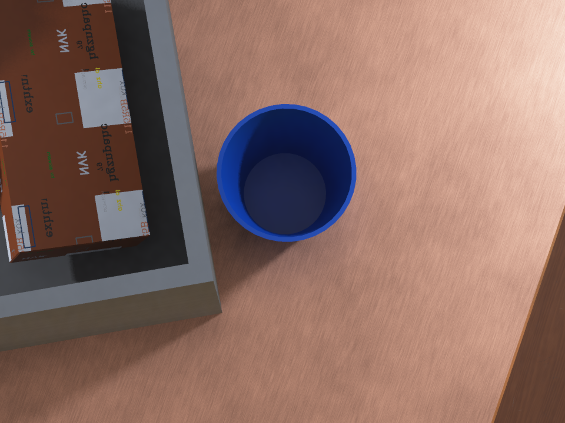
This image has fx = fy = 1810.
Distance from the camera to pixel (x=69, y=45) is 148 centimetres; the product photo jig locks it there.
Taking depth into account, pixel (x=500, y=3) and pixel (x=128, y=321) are 42 centimetres apart.
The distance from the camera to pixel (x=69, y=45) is 148 centimetres.
